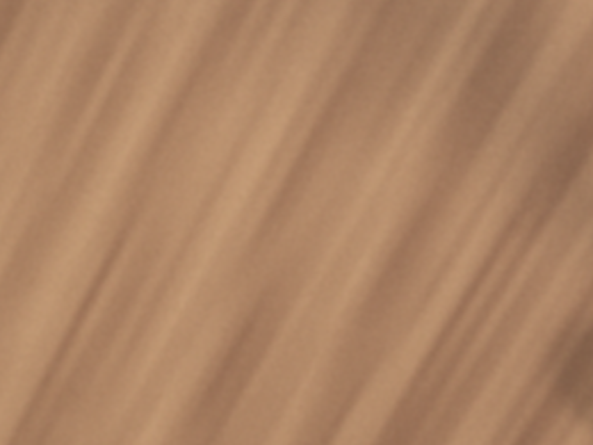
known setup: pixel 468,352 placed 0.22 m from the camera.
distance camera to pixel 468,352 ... 0.22 m
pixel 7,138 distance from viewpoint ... 0.215 m
